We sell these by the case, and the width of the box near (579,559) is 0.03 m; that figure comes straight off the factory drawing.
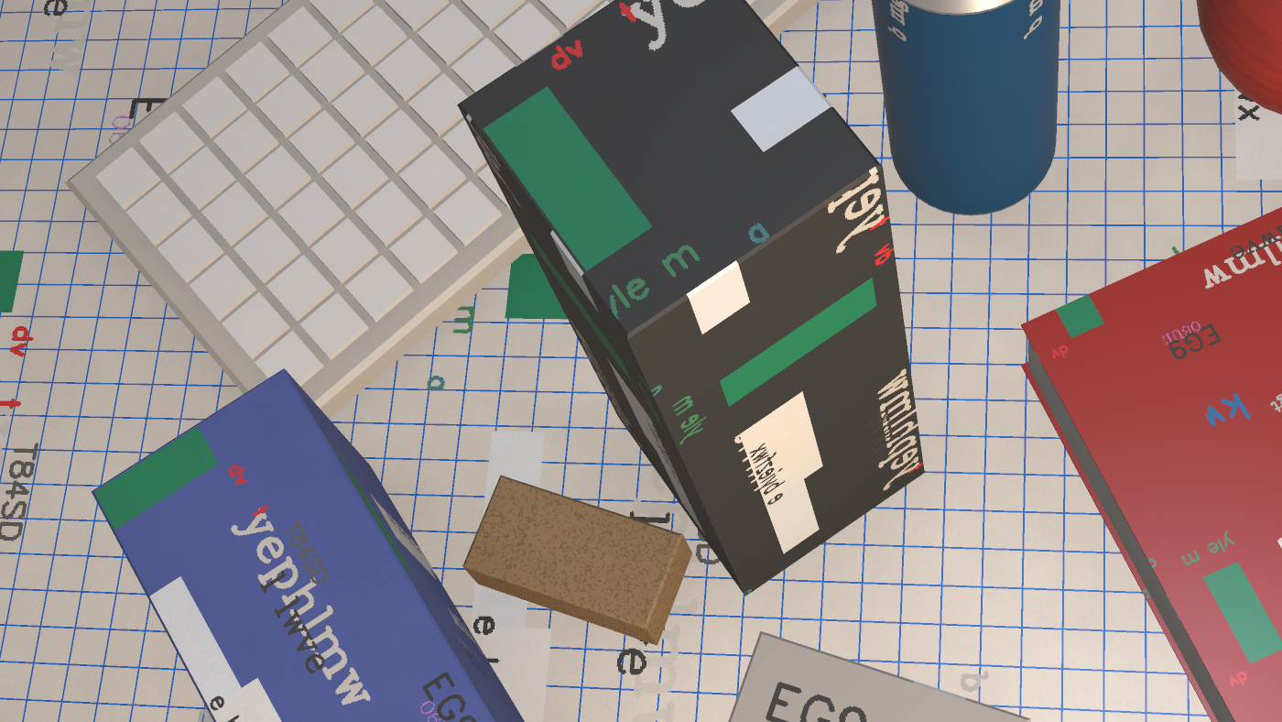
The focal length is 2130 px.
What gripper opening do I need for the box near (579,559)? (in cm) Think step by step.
Actual size = 3.0 cm, as given
Answer: 3.0 cm
